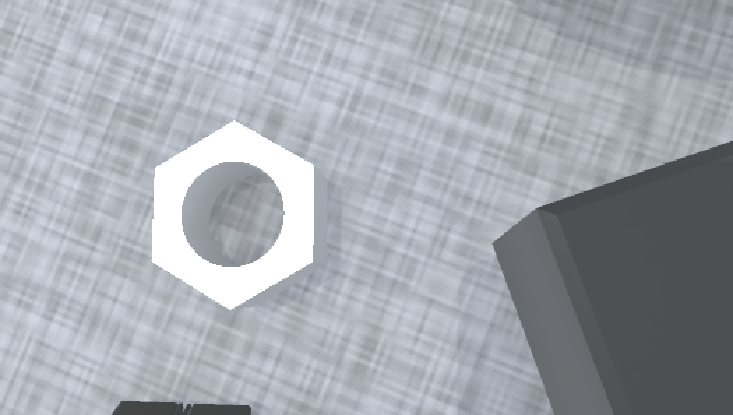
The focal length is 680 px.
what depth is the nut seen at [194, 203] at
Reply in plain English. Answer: In camera coordinates, the nut seen at [194, 203] has a depth of 0.112 m.
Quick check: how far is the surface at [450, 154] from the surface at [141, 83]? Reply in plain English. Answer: As the crow flies, the surface at [450, 154] to the surface at [141, 83] is 0.058 m.
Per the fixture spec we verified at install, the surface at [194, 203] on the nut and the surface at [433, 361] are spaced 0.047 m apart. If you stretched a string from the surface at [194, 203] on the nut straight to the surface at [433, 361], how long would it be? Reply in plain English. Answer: The 3D distance between the surface at [194, 203] on the nut and the surface at [433, 361] comes to 0.047 m.
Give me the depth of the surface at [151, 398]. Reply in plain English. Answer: Seen from the camera, the surface at [151, 398] lies at a depth of 0.117 m.
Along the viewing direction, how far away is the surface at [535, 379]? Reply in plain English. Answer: The z-distance from the camera to the surface at [535, 379] is 0.111 m.
